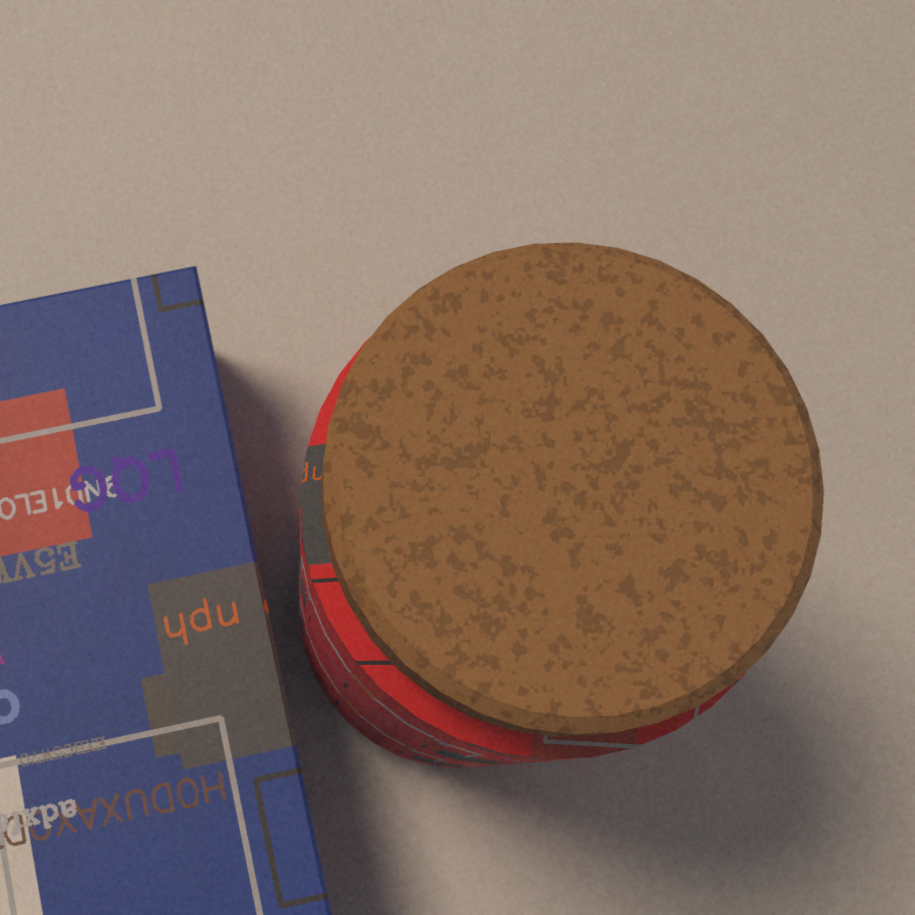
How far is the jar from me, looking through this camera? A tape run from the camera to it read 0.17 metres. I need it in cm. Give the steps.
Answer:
Distance from the camera = 17.0 cm (from the question)
Answer: 17.0 cm
